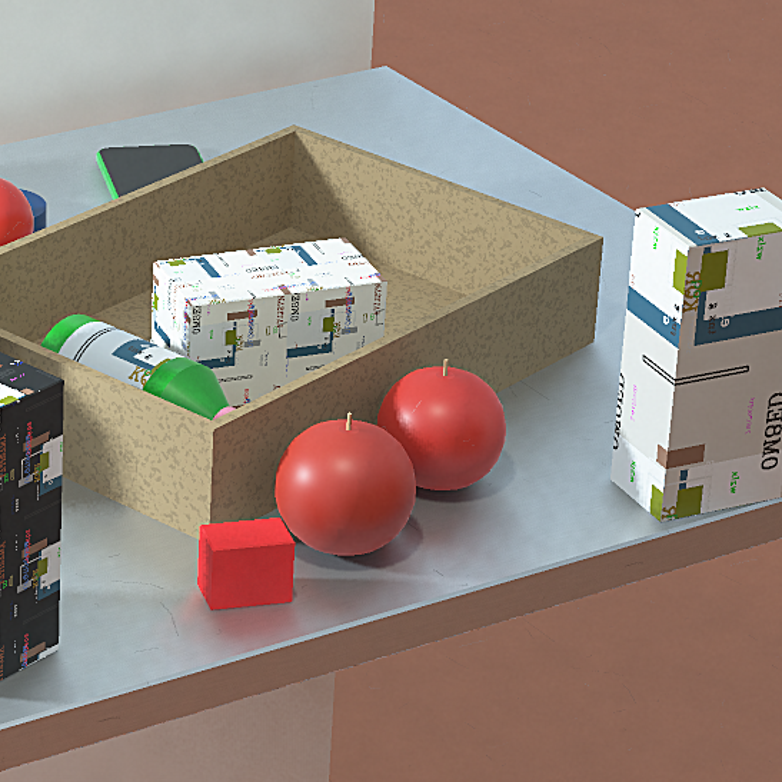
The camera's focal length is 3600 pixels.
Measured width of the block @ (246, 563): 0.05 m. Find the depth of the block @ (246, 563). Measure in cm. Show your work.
True size ~ 5.0 cm (from the question)
Edges: (197, 568), (293, 559)
Size in the image = sqrt((293 - 197)**2 + (568 - 559)**2) = 96 px
Depth = focal length * true size / size in the image = 3600 * 5.0 / 96 = 187.5 cm
